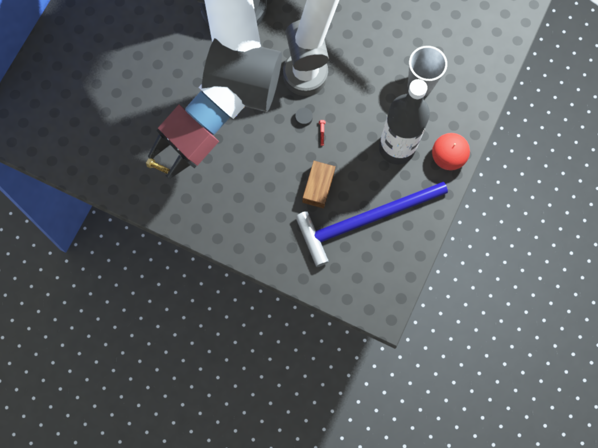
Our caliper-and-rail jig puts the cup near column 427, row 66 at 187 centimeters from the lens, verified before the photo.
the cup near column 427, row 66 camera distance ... 187 centimeters
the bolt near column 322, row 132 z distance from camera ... 186 centimeters
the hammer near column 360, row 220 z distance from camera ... 179 centimeters
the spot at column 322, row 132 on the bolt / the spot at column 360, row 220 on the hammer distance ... 21 centimeters
